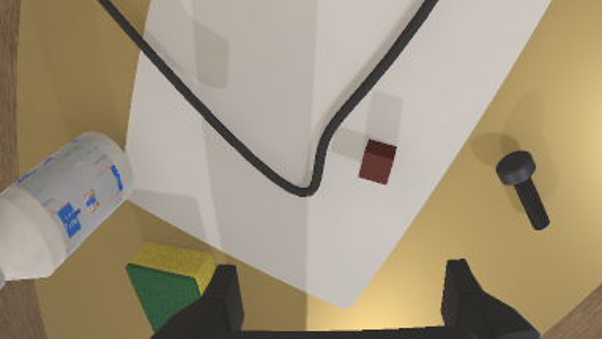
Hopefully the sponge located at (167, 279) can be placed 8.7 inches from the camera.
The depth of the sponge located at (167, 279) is 12.6 inches.
